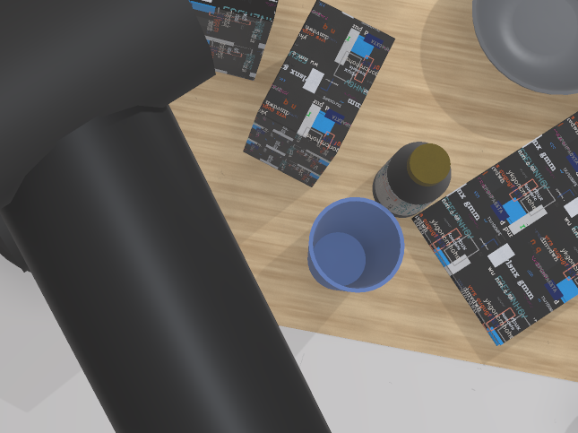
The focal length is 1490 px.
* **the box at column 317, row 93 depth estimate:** 1067mm.
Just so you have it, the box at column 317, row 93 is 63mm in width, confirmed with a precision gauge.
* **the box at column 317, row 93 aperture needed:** 63mm.
